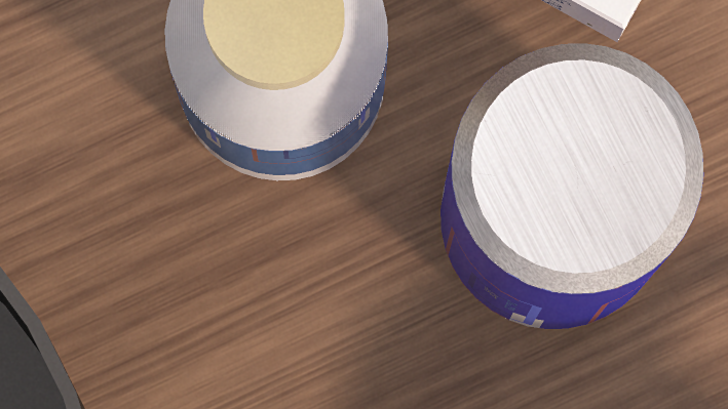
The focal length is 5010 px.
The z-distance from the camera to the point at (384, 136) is 118.4 cm.
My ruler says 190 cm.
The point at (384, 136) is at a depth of 190 cm.
